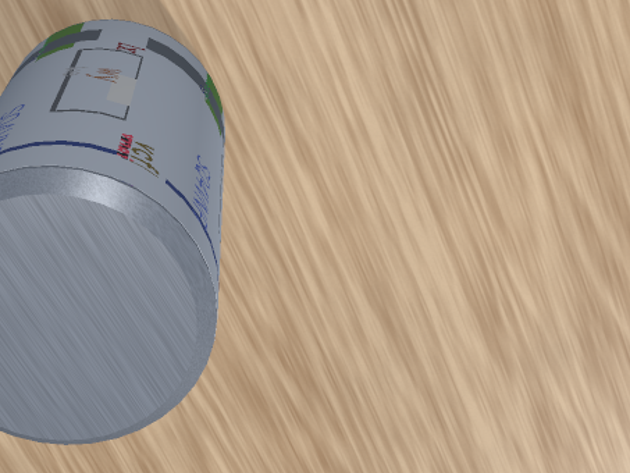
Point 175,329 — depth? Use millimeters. 235
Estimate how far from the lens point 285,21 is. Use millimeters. 333
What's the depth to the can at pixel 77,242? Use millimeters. 225
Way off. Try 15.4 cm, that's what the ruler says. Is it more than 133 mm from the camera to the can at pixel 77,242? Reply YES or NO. YES
